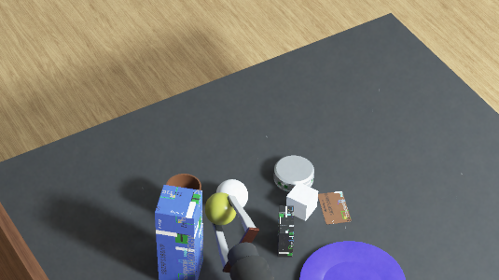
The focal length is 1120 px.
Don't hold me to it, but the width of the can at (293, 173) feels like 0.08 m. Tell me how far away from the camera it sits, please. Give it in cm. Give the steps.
Actual span ~ 8.3 cm
Edge pixels: (274, 174), (313, 174)
Apparent span = 313 - 274 = 39 px
Distance = focal length * actual span / apparent span = 1120 * 8.3 / 39 = 238.4 cm
